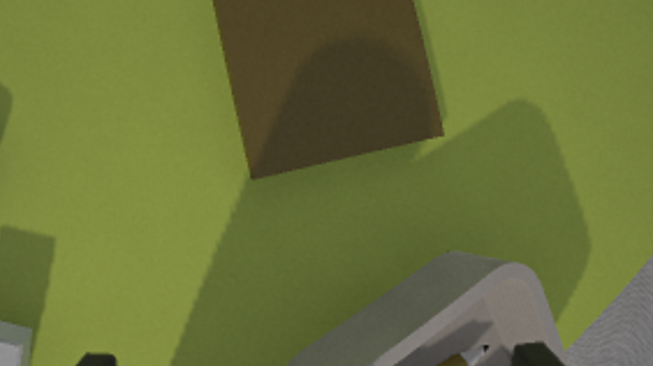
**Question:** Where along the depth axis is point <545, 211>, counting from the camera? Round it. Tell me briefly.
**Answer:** Close to 32 cm.

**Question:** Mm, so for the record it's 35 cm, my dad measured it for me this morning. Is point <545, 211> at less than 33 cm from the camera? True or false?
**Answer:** False

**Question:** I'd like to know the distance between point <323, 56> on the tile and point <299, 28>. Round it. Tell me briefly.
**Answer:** 2 cm

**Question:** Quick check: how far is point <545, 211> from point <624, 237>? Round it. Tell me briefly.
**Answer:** It comes to 10 cm.

